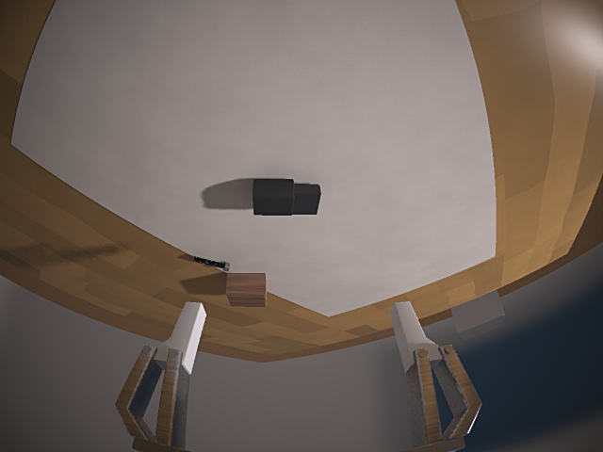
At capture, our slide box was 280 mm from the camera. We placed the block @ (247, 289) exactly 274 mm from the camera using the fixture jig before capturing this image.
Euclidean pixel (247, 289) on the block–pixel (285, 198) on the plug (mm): 141
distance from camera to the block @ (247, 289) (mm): 274
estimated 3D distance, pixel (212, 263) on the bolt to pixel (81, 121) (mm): 177
